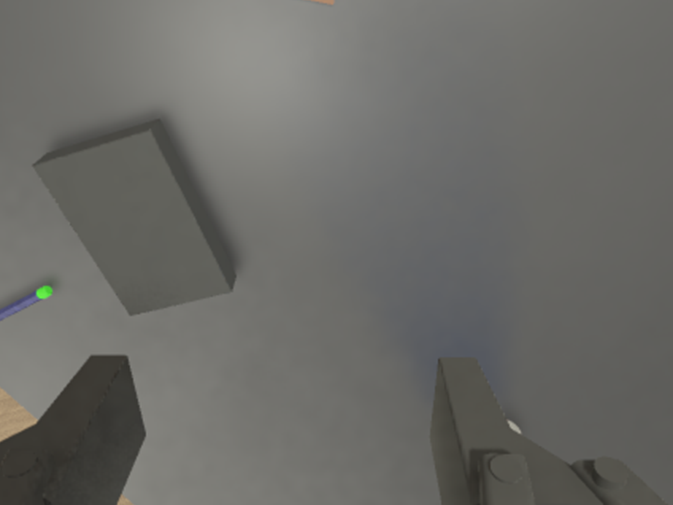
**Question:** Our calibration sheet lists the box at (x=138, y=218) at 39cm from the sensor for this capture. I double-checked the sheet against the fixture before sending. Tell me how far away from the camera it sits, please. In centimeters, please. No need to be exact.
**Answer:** 39

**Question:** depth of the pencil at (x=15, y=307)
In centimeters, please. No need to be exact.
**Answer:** 46

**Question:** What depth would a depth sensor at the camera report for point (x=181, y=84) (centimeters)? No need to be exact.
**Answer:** 36

